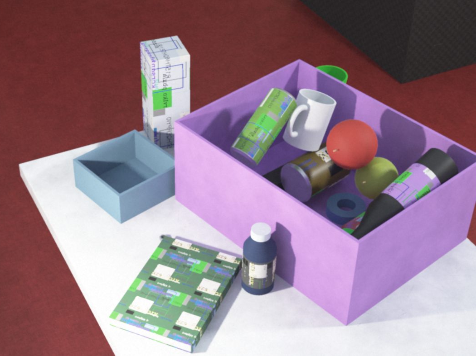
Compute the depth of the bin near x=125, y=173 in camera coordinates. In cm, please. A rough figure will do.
170 cm or so.
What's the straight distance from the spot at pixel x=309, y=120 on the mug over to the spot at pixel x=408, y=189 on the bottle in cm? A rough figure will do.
roughly 24 cm
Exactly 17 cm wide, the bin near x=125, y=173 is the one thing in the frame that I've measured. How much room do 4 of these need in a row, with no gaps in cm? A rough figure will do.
That comes to 68 cm.
